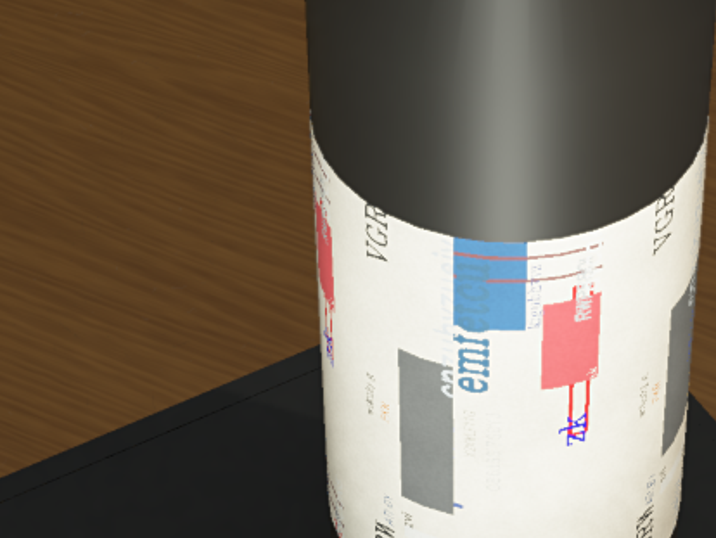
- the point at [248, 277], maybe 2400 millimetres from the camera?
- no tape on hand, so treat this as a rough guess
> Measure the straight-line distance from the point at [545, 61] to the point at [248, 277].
Somewhere around 1833 millimetres.
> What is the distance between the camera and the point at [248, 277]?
Looks like 2340 millimetres.
